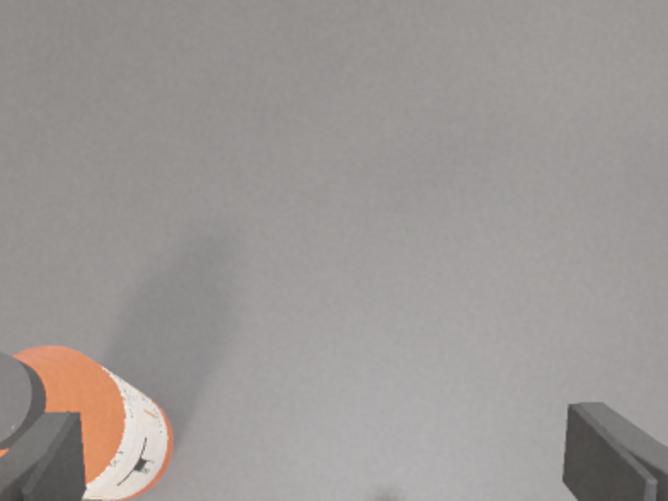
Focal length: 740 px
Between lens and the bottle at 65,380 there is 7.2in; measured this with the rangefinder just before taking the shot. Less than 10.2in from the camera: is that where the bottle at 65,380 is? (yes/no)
Yes
